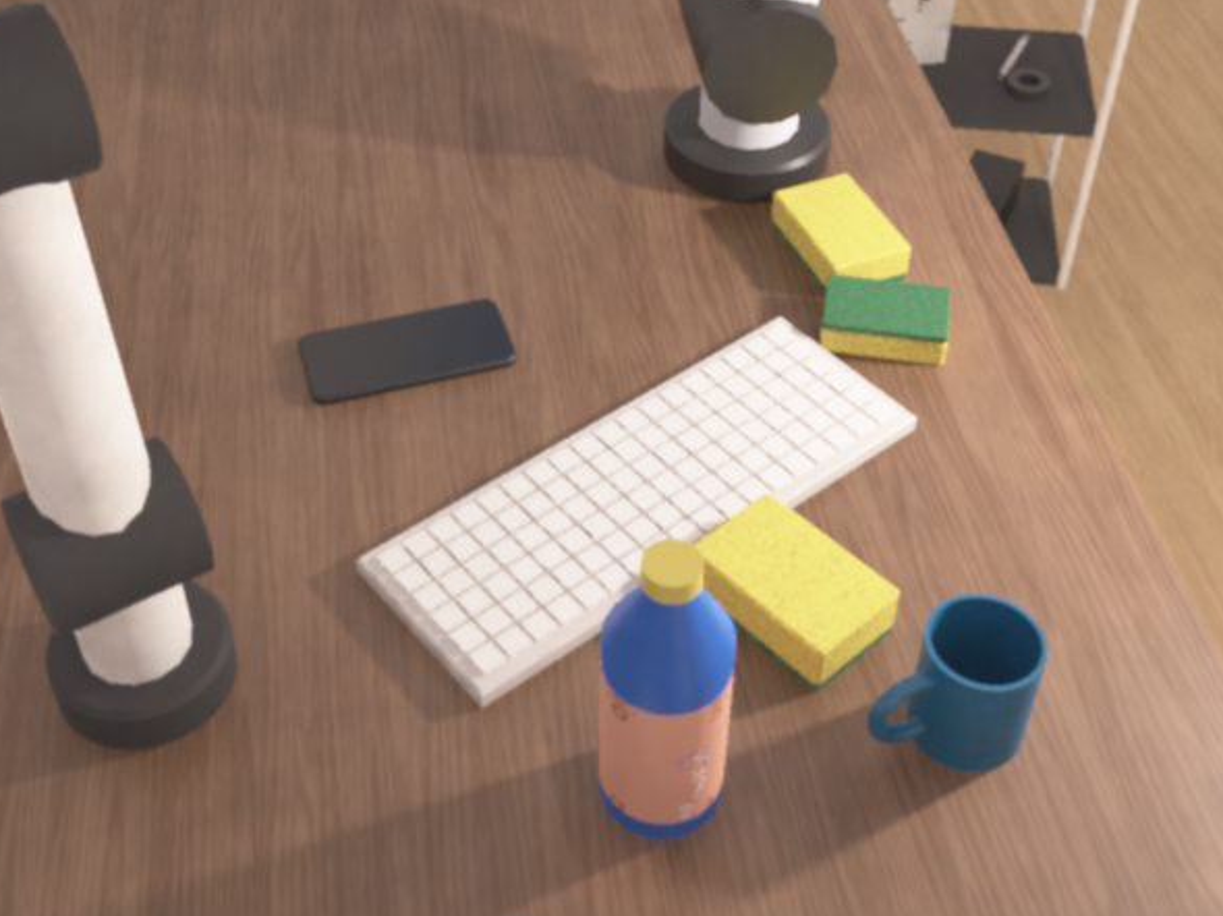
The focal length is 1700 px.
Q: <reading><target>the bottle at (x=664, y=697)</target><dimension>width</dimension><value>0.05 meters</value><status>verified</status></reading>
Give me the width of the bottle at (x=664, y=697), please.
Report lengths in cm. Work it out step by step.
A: Actual size = 5.0 cm (as stated)
So the width is 5.0 cm.
